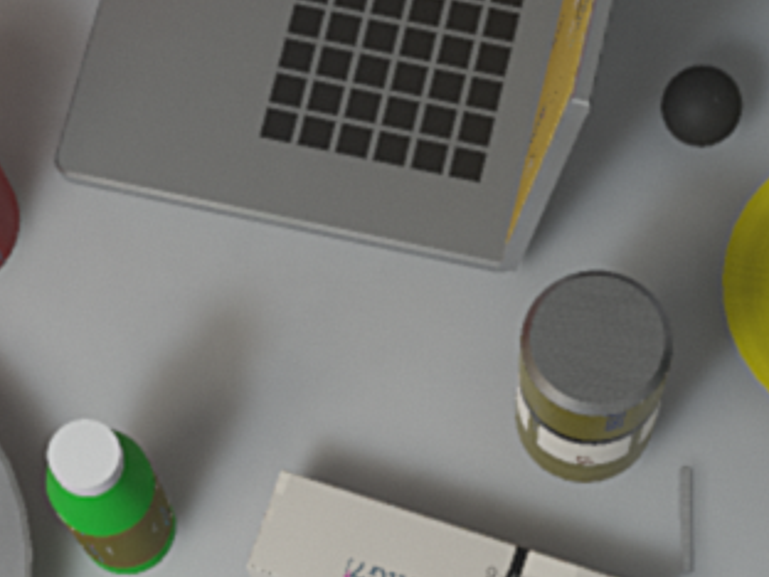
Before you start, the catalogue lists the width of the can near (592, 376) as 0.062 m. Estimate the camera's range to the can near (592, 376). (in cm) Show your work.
Physical size = 6.2 cm (your figure)
Opposite edges: (518, 371), (663, 382)
Apparent size = √((663 - 518)² + (382 - 371)²) = 145 px
Focal length ≈ 2350 px
Depth = focal length · physical size / apparent size = 2350 · 6.2 / 145 = 100.5 cm
